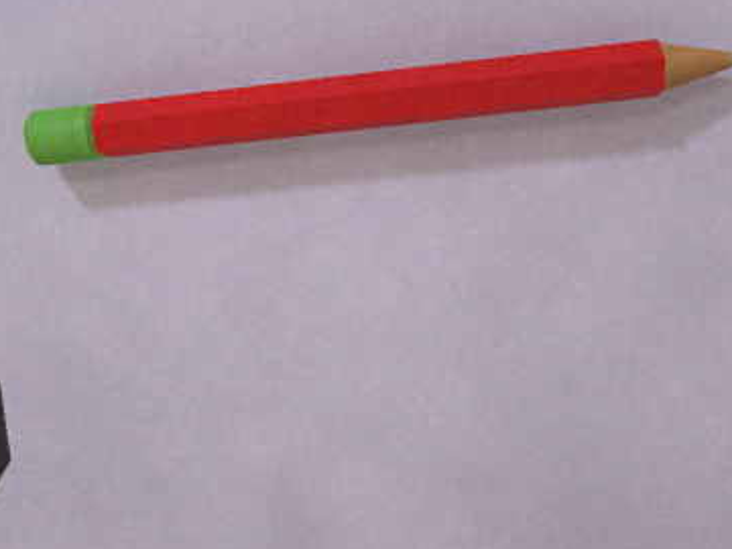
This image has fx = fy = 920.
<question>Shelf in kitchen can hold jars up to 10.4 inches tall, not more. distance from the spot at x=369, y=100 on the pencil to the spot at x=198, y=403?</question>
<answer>Roughly 3.1 inches</answer>
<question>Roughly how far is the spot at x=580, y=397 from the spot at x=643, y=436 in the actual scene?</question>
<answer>Roughly 0.7 inches</answer>
